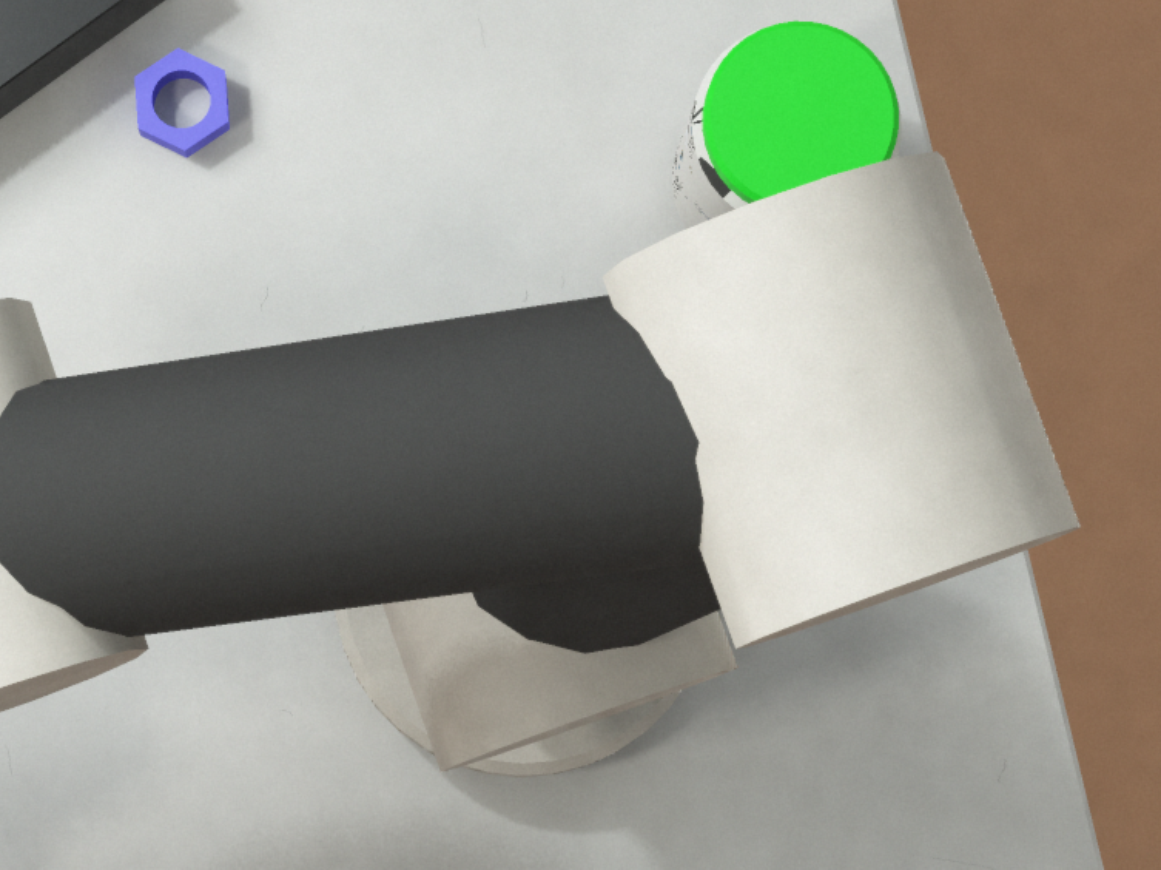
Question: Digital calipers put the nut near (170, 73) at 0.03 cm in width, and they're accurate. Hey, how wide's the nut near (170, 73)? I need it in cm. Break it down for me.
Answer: 0.03 cm can't be right, so I'll go by the picture.
Depth ~ 163.4 cm
Opposite edges: (138, 105), (227, 99)
Size in pixels = sqrt((227 - 138)**2 + (105 - 99)**2) = 89 px
Focal length ~ 4610 px
Real size = depth * size in pixels / focal length = 163.4 * 89 / 4610 = 3.2 cm
